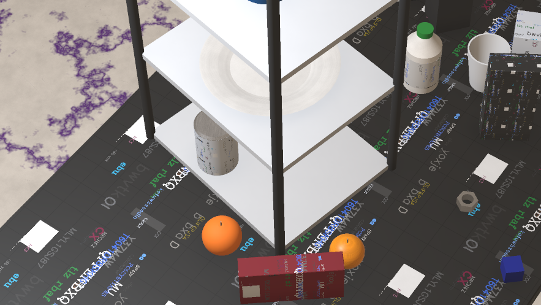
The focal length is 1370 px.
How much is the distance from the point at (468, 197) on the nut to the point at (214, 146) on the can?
The distance is about 0.45 m.
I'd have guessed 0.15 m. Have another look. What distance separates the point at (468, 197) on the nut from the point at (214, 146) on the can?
Looks like 0.45 m.
